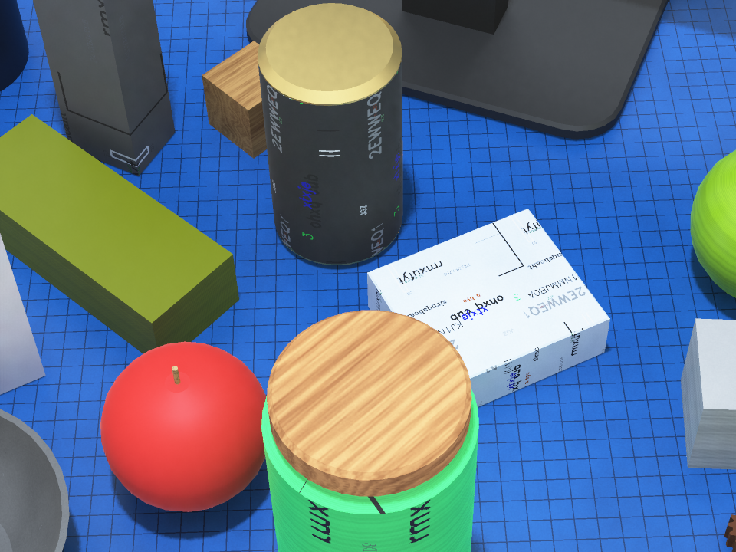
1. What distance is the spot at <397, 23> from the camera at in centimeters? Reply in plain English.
The distance from the camera to the spot at <397, 23> is 87.8 cm.
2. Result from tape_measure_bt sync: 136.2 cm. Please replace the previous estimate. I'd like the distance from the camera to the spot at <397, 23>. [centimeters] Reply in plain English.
The distance from the camera to the spot at <397, 23> is 136.2 cm.
